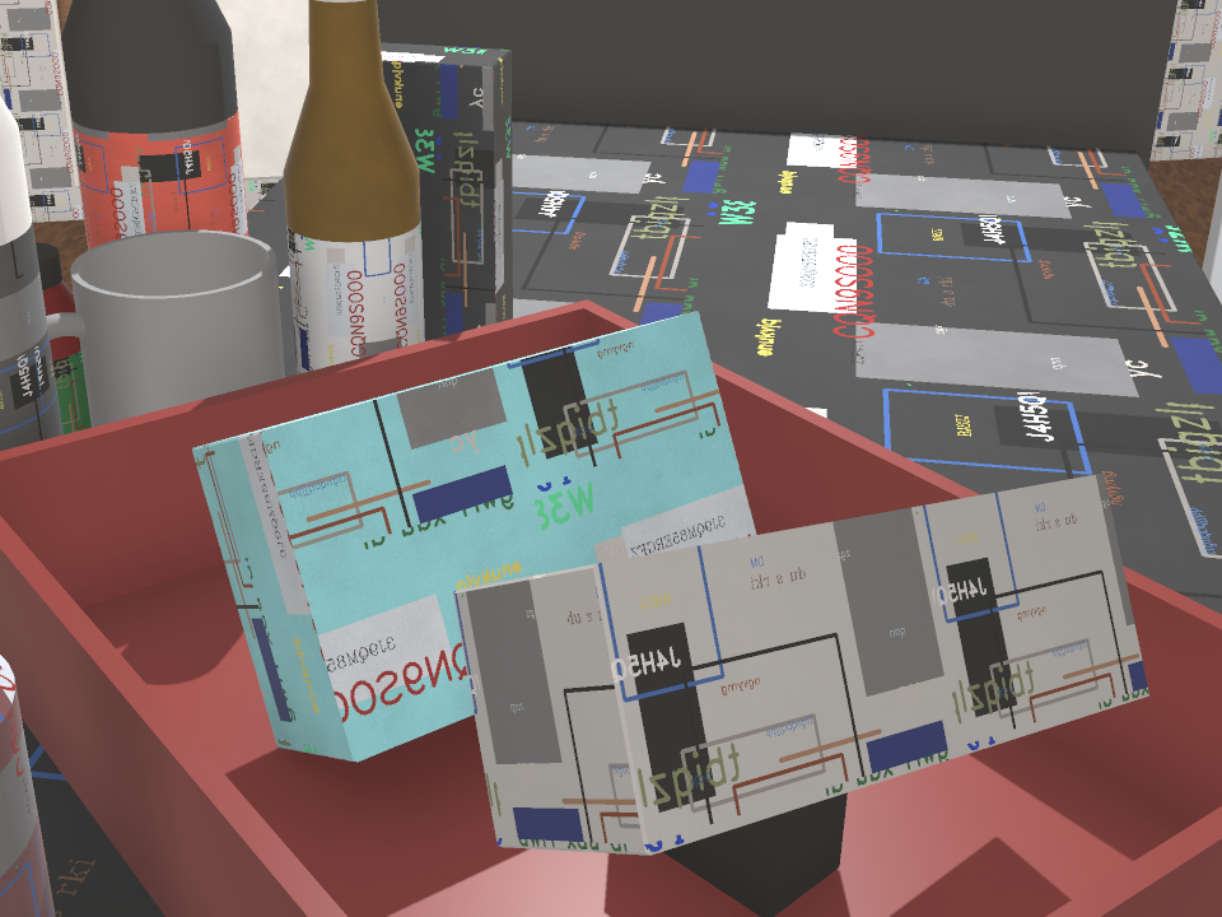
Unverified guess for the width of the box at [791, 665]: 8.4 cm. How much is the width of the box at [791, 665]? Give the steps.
Distance from the camera ~ 41.0 cm
Endpoints: (780, 531), (828, 797)
Span in pixels = sqrt((828 - 780)**2 + (797 - 531)**2) = 270 px
Focal length ~ 1630 px
True span = distance from the camera * span in pixels / focal length = 41.0 * 270 / 1630 = 6.8 cm
